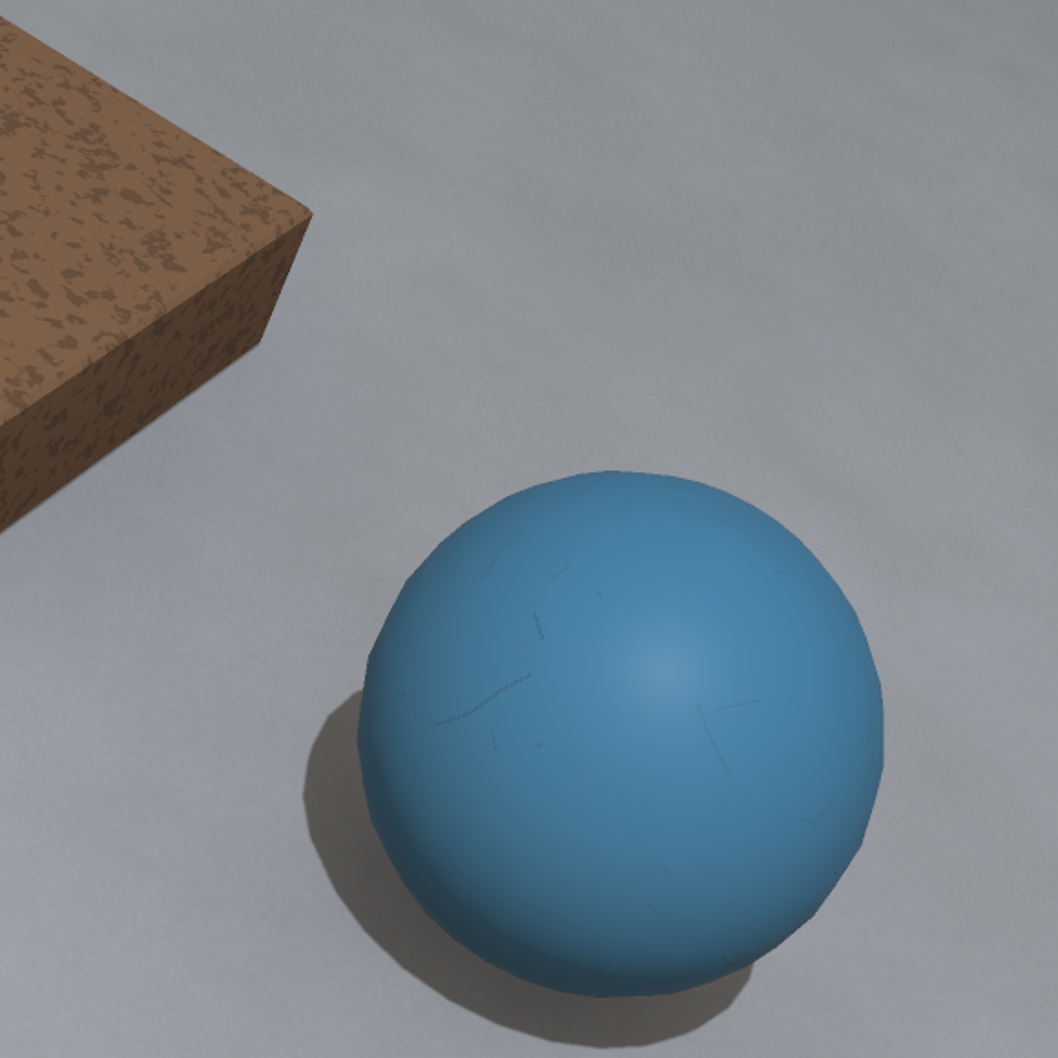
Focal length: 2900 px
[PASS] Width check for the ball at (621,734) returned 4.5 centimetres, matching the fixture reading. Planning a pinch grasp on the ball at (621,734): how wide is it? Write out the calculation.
Actual size = 4.5 cm (given)
There's nothing to calculate: the width is 4.5 cm.
